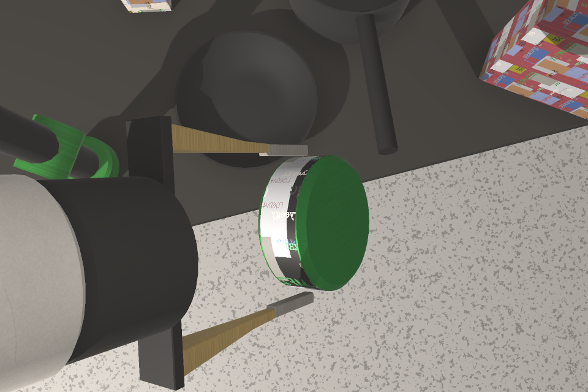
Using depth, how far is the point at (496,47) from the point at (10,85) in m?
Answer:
0.629 m
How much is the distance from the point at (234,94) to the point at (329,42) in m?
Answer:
0.144 m
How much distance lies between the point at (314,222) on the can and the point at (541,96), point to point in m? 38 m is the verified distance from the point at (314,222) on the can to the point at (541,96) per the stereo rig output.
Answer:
Roughly 0.504 m. The 38 m figure must have the wrong number or unit.
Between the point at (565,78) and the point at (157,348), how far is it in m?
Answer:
0.573 m
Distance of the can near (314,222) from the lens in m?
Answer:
0.309 m
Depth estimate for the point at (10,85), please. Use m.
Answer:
0.703 m
